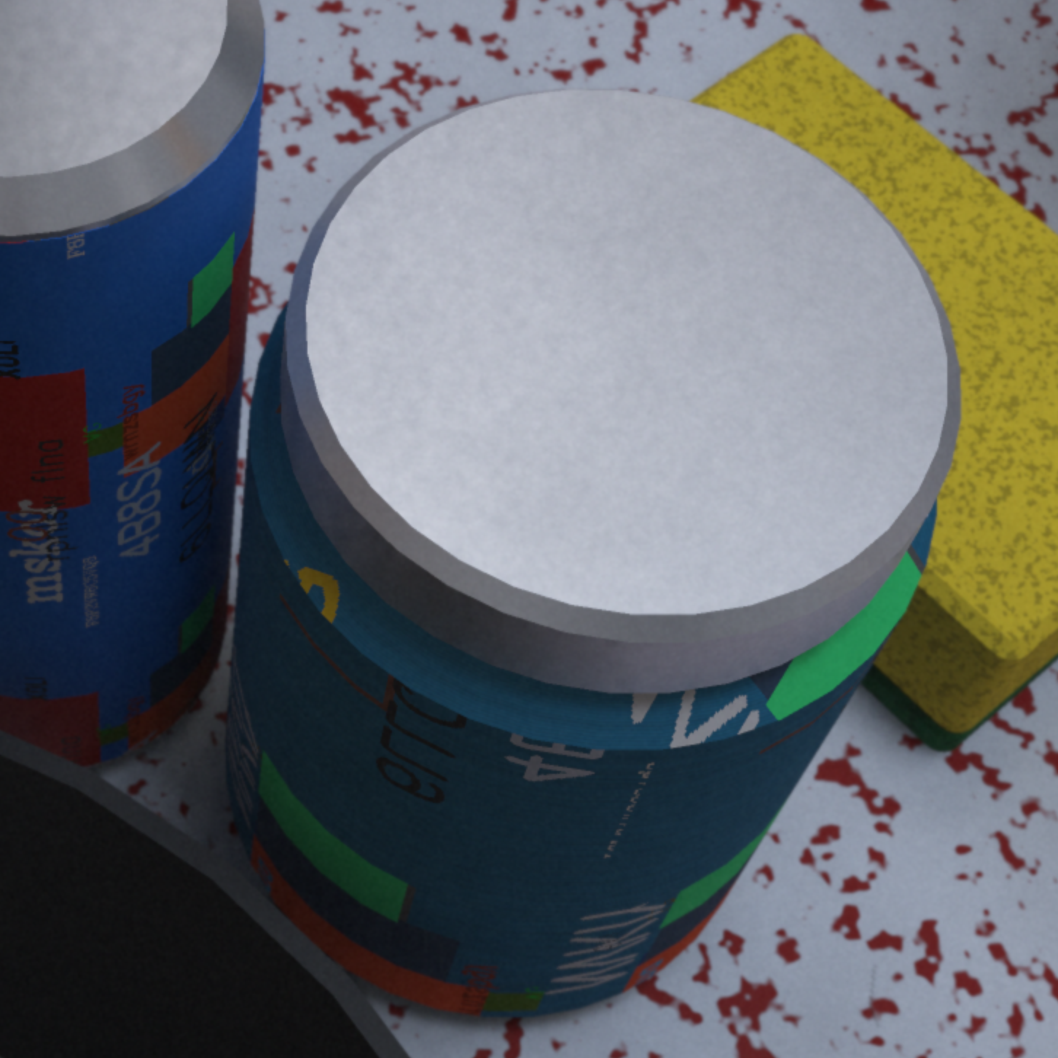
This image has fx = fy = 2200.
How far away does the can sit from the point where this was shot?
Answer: 0.222 metres
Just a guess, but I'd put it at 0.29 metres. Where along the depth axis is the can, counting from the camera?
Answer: 0.222 metres
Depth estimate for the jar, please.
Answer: 0.216 metres
